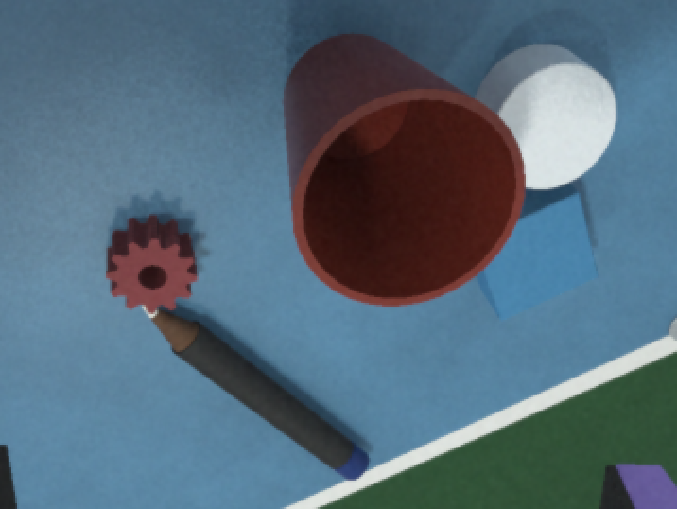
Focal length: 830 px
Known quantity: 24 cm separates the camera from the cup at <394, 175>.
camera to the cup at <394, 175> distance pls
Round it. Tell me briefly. In camera coordinates, the cup at <394, 175> has a depth of 24 cm.
